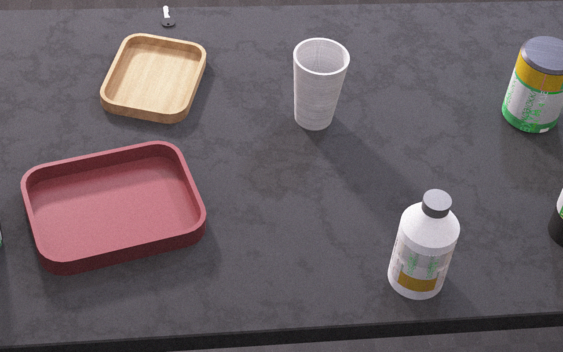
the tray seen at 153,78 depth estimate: 133.4 cm
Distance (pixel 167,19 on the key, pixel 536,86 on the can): 51.7 cm
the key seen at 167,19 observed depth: 141.9 cm
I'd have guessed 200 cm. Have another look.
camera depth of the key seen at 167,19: 141.9 cm
